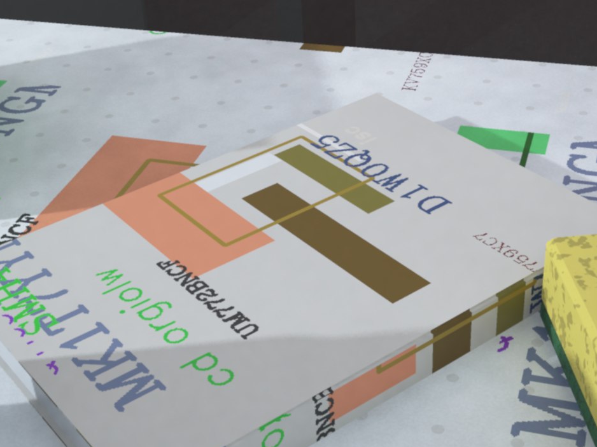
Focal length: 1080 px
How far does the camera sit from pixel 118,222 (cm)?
Estimated at 37.7 cm.
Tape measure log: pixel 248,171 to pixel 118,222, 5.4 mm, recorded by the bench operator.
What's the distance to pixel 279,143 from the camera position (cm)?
Its depth is about 41.8 cm.
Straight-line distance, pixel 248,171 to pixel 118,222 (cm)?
About 5.4 cm, going by the photo. Is 5.4 mm a typo?
